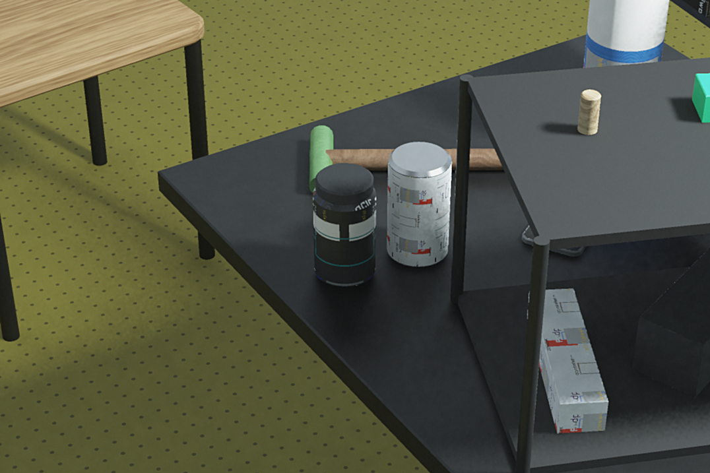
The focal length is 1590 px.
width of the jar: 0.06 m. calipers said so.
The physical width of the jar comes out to 0.06 m.
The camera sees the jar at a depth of 1.53 m.
